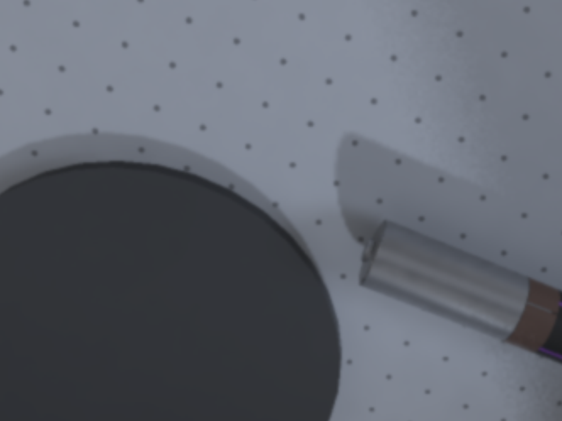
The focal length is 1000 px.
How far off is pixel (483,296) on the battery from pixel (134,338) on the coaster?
7.5 centimetres.
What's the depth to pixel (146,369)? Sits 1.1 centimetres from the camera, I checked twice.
1.1 centimetres can't be right. It looks like about 22.1 centimetres.
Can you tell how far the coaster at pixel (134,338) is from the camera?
21.8 centimetres.
